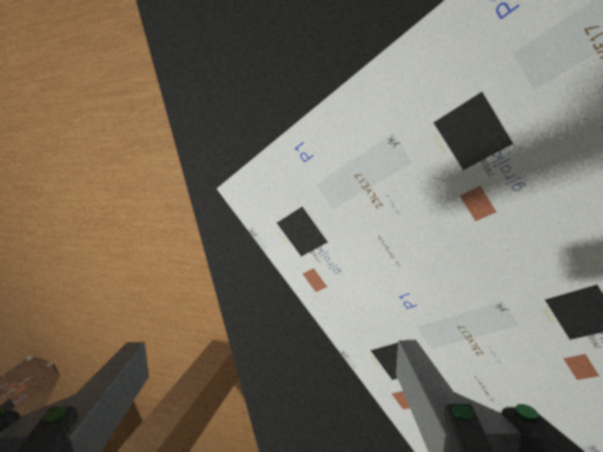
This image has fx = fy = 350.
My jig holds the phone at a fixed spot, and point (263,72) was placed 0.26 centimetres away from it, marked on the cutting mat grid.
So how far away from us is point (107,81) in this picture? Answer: It's 121.2 centimetres away.
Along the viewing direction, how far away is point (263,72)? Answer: About 14 centimetres, going by the photo. Is 0.26 centimetres a typo?
